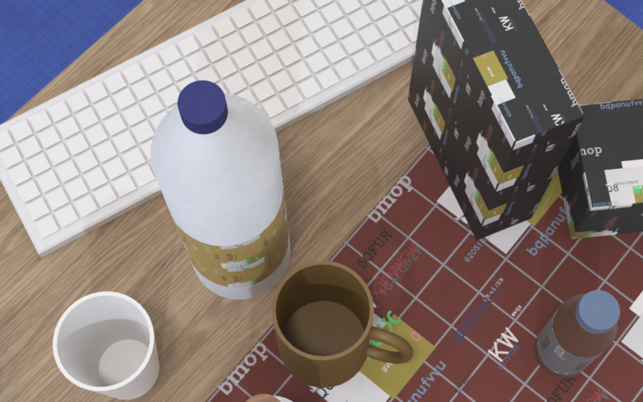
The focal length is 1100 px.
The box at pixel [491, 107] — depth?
About 0.79 metres from the camera.
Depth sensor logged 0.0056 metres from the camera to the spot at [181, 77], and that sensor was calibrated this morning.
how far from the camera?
0.0056 metres can't be right. It looks like about 1.01 metres.
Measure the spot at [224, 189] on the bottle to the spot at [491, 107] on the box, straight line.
Straight line: 0.2 metres.
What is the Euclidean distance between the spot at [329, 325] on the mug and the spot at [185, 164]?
Roughly 0.28 metres.
